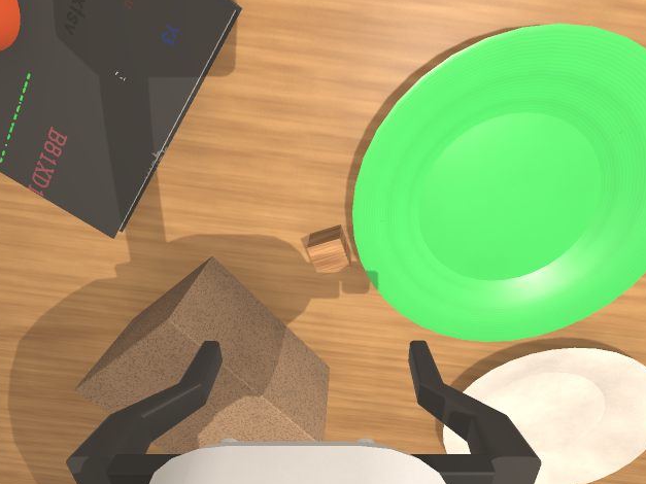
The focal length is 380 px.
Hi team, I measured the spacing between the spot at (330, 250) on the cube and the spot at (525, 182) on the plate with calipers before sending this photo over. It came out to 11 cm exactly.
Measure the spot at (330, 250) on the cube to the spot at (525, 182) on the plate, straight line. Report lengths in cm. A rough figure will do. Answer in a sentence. The segment joining the spot at (330, 250) on the cube and the spot at (525, 182) on the plate has a length of 11 cm.
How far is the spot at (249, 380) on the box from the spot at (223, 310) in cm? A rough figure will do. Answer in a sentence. The vector from the spot at (249, 380) on the box to the spot at (223, 310) has a length of 4 cm.
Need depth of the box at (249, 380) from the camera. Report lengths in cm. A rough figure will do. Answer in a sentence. The distance between the lens and the box at (249, 380) is 20 cm.
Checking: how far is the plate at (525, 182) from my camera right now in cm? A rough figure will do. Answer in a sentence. Along the camera's viewing axis, the plate at (525, 182) is 20 cm out.
